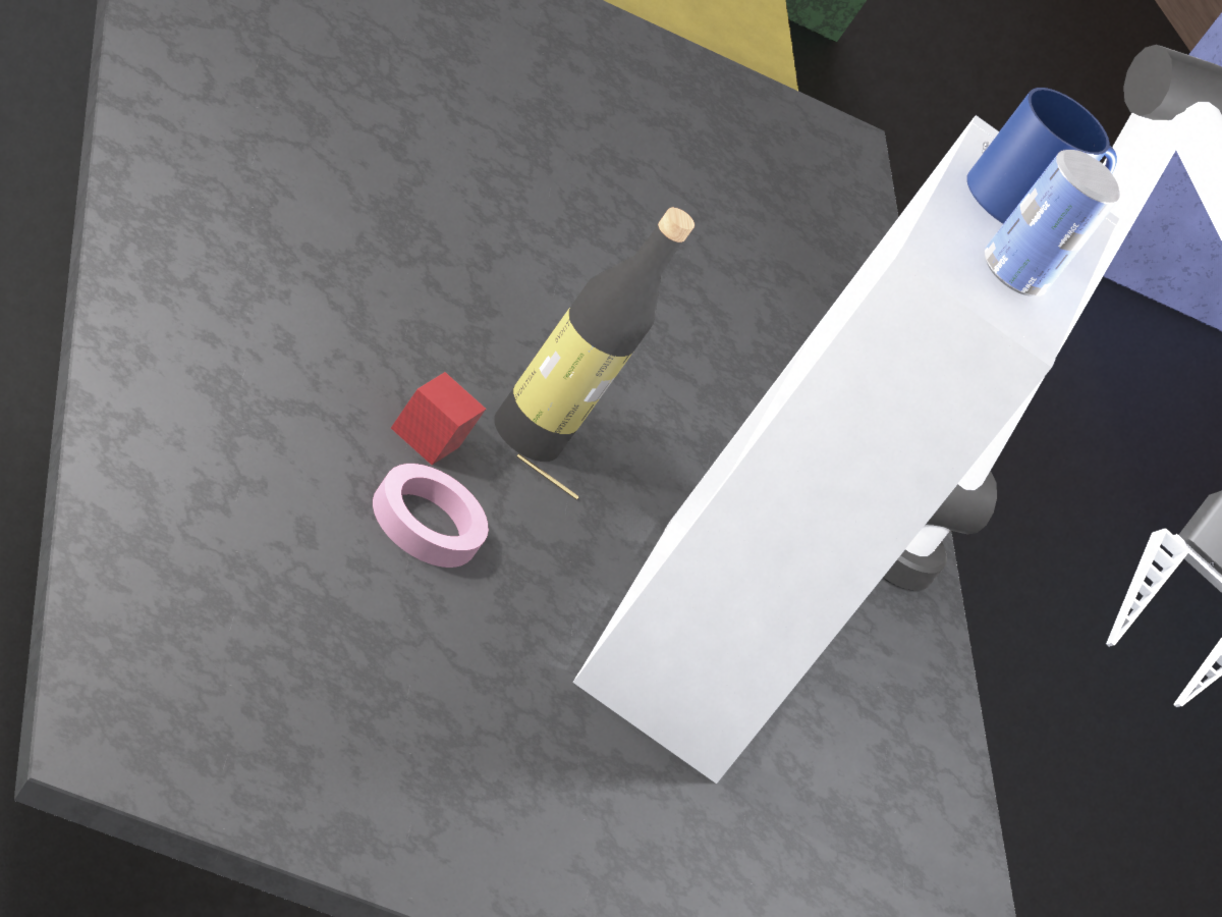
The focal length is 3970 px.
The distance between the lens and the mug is 11.5 feet.
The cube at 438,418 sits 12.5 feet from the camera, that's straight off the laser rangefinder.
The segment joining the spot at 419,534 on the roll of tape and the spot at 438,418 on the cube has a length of 0.5 feet.
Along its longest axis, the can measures 0.4 feet.
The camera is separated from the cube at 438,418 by 12.5 feet.
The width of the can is 0.2 feet.
